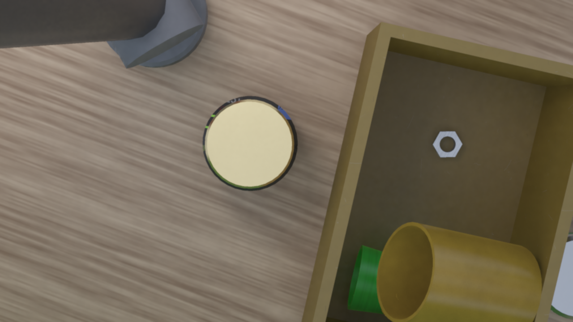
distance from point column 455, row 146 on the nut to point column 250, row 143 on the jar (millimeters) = 230
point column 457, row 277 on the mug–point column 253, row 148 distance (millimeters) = 220
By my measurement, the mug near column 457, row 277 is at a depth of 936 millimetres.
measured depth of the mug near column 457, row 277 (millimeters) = 936
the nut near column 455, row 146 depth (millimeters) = 1123
